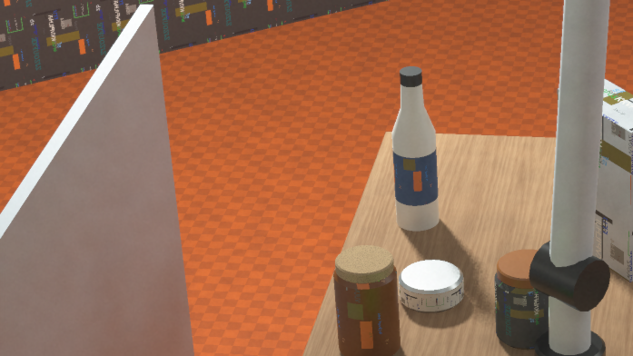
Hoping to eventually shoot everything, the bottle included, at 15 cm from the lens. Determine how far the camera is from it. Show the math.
Physical size ≈ 5.8 cm
Endpoints: (392, 149), (435, 147)
Size in the image = √((435 - 392)² + (149 - 147)²) = 43 px
Focal length ≈ 2060 px
Depth = focal length · physical size / size in the image = 2060 · 5.8 / 43 = 277.9 cm
